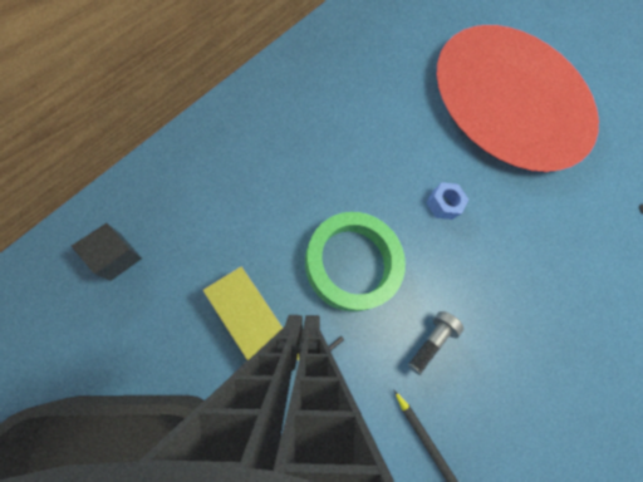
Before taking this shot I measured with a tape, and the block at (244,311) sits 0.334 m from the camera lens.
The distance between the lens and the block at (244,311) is 0.334 m.
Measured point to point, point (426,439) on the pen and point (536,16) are 0.78 m apart.
